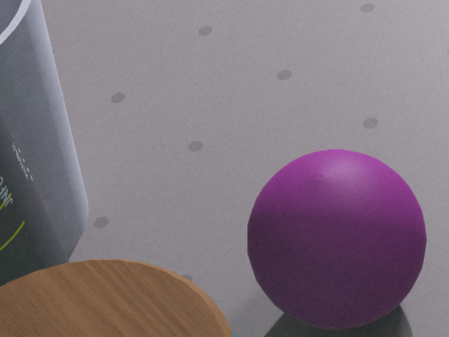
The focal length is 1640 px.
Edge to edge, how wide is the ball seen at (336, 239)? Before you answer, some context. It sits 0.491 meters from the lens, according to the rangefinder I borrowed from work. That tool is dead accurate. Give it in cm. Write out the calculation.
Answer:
Depth ≈ 49.1 cm (given)
Opposite edges: (247, 239), (426, 239)
Size in pixels = 426 - 247 = 179 px
Actual size = depth · size in pixels / focal length = 49.1 · 179 / 1640 = 5.4 cm
